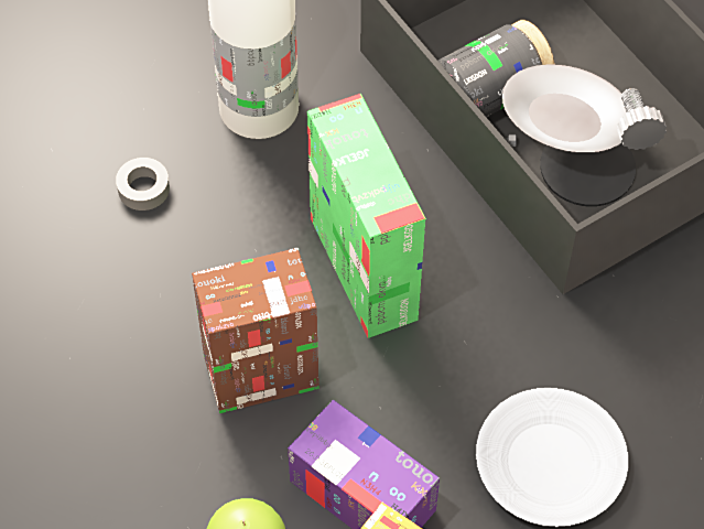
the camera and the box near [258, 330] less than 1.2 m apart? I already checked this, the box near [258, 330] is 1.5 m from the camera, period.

no

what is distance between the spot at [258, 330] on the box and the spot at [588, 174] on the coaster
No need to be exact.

It comes to 0.4 m.

